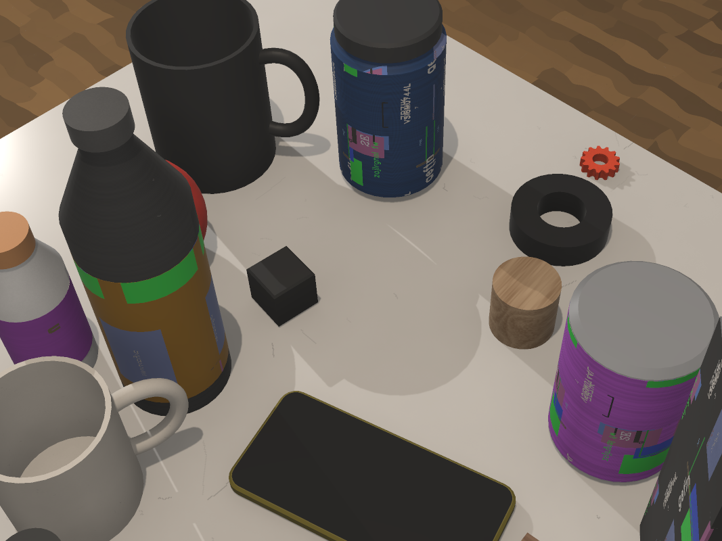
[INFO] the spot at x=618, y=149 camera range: 0.737 m
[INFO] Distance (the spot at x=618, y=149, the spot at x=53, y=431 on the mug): 0.429 m
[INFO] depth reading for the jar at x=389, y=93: 0.635 m
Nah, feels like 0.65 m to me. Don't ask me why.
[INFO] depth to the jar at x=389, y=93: 0.635 m
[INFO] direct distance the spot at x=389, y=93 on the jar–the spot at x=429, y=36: 0.043 m
